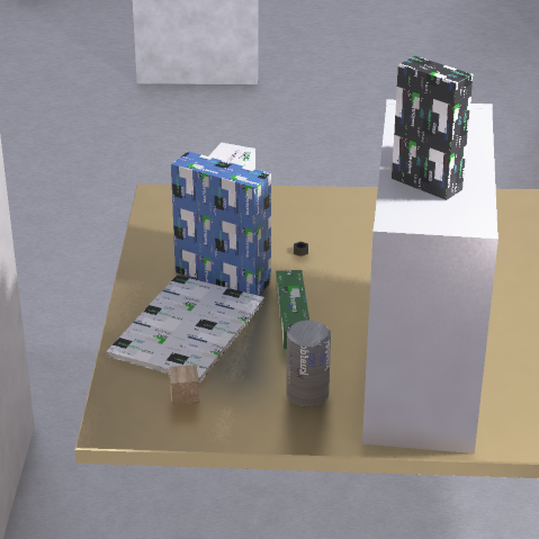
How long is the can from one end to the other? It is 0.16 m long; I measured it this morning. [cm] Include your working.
Real size = 16.0 cm (given)
There's nothing to calculate: the length is 16.0 cm.
